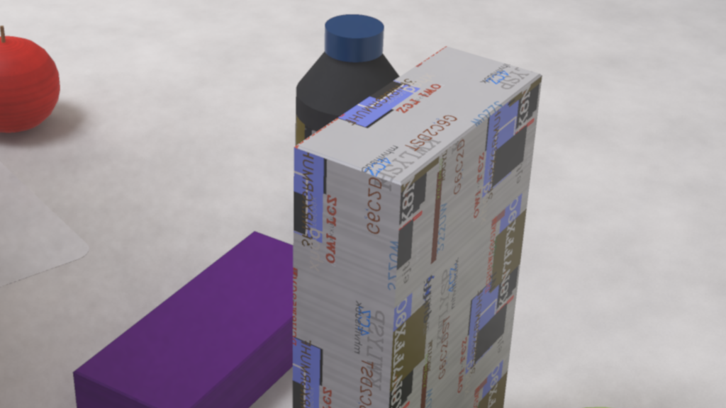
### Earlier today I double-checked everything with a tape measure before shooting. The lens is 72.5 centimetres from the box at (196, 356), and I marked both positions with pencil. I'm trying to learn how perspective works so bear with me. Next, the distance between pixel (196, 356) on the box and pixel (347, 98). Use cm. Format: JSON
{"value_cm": 20.5}

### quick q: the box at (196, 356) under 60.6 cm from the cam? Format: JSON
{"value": false}

